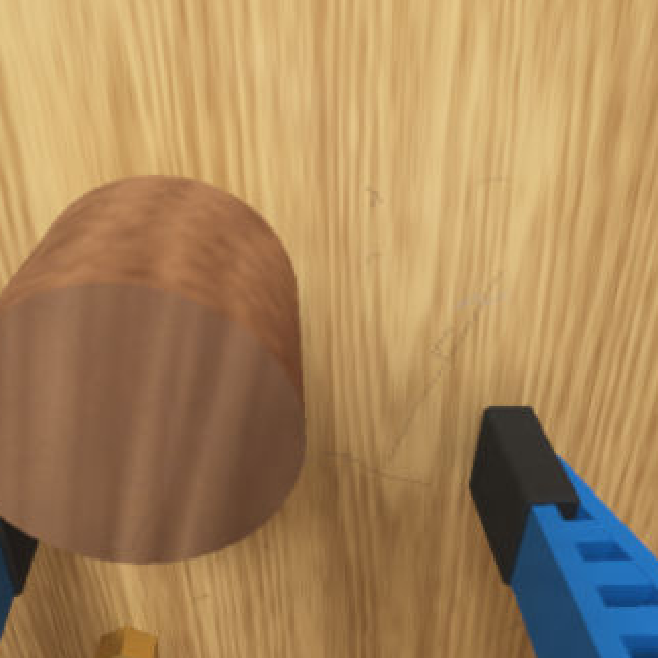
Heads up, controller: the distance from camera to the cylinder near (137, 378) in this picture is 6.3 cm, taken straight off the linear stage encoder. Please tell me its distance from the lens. 6.3 cm
